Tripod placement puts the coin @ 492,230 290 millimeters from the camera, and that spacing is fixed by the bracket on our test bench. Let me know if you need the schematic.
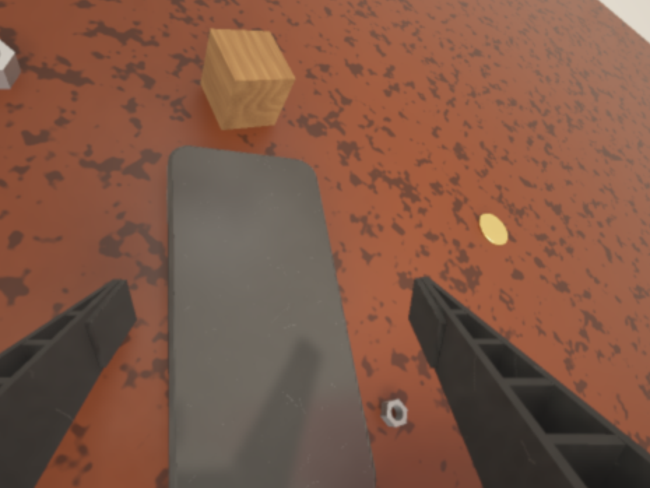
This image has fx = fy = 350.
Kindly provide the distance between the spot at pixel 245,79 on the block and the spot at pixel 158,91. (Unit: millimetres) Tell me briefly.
Straight line: 61 millimeters.

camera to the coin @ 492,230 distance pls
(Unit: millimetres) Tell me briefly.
290 millimeters, going by the figure you gave.

